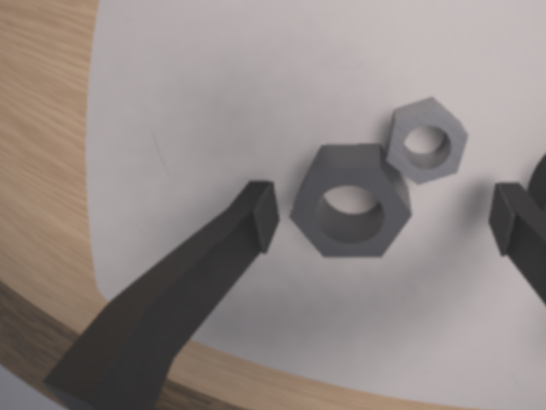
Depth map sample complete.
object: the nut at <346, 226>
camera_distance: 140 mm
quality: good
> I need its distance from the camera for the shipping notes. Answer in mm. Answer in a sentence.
Relative to the camera, the nut at <346, 226> sits at a depth of 140 mm.
